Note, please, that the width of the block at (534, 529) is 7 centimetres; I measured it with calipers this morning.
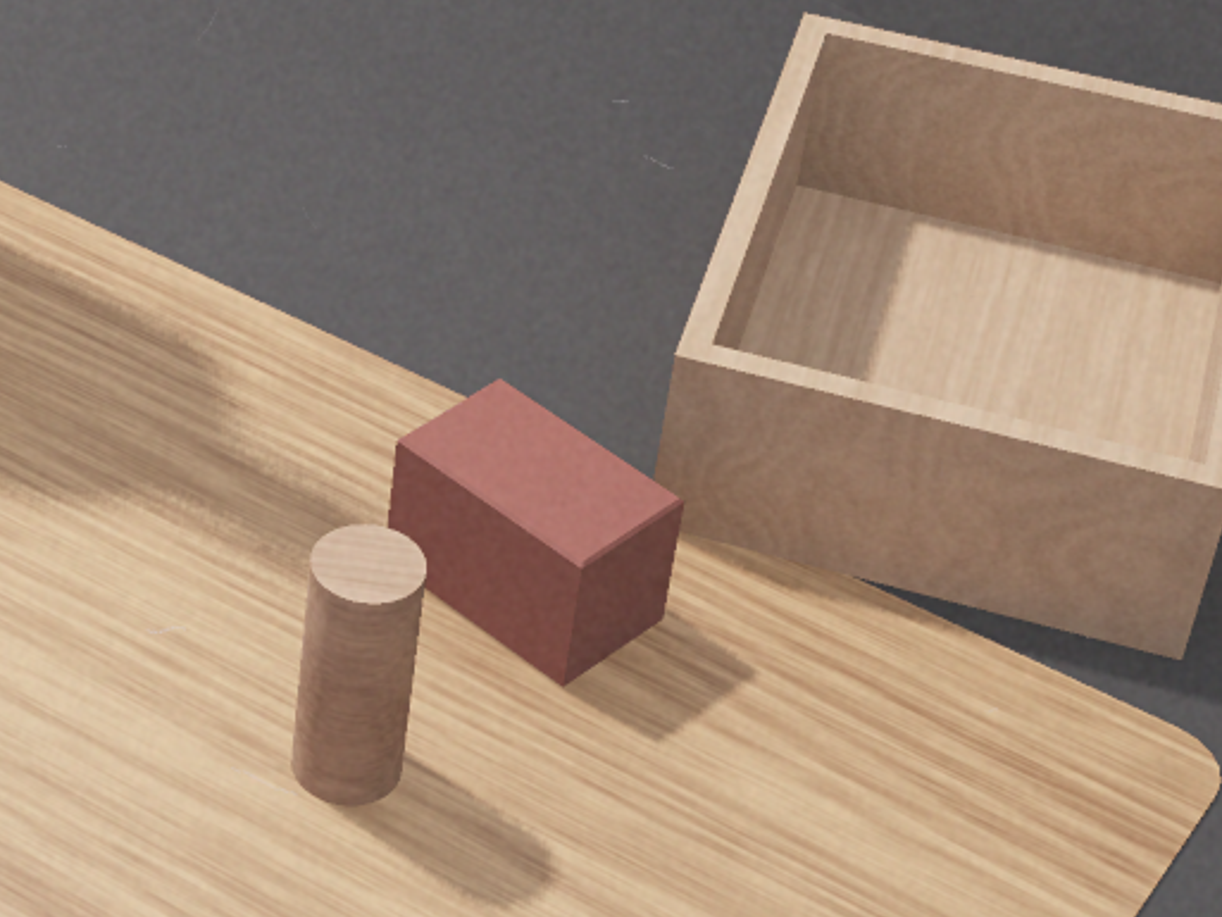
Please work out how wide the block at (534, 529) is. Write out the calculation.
True size ≈ 7.0 cm (given)
There's nothing to calculate: the width is 7.0 cm.
